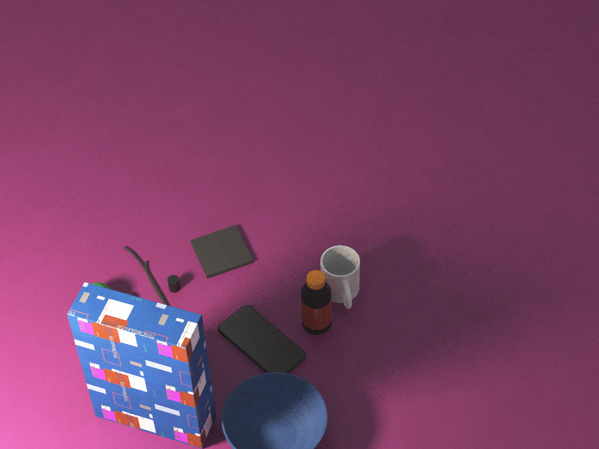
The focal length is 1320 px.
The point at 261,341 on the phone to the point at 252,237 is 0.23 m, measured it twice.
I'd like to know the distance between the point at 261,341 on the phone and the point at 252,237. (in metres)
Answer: 0.23 m
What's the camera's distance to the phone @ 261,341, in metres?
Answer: 2.22 m
